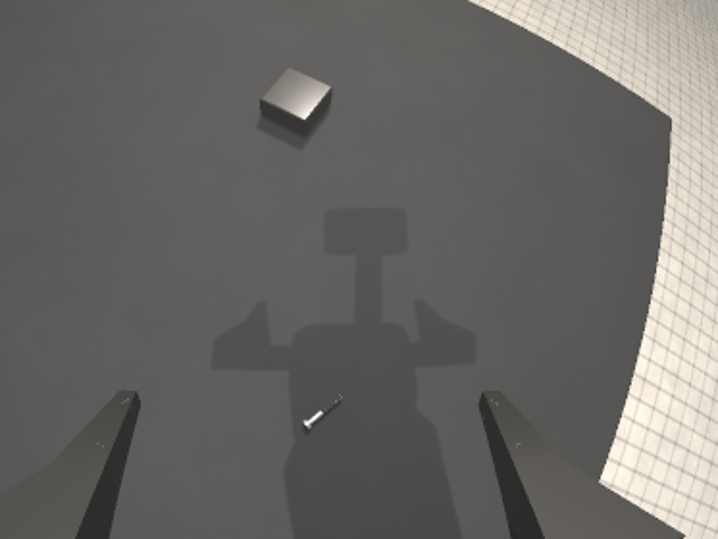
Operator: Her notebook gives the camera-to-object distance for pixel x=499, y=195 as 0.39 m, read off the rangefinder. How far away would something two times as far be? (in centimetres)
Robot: 78 centimetres
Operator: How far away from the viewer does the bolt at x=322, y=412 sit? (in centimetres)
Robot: 30.6 centimetres
